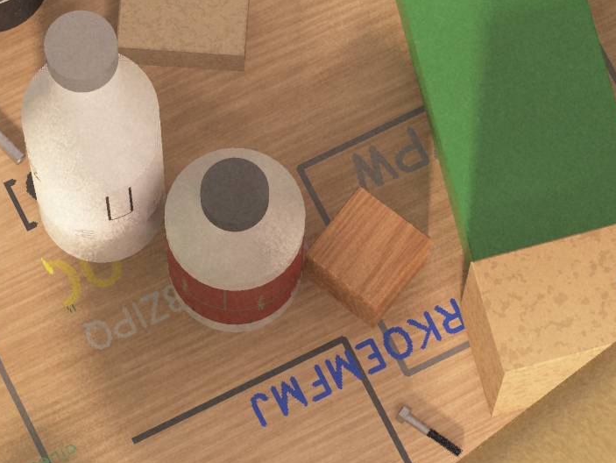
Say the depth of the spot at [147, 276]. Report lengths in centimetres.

Around 166 cm.

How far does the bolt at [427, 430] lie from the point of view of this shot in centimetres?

Around 164 cm.

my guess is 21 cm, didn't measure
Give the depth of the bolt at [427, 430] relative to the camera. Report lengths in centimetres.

Around 164 cm.

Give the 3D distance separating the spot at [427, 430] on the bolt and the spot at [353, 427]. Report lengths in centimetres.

Around 3 cm.

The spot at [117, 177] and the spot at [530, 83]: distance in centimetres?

Around 23 cm.

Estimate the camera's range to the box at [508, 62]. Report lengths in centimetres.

Around 167 cm.

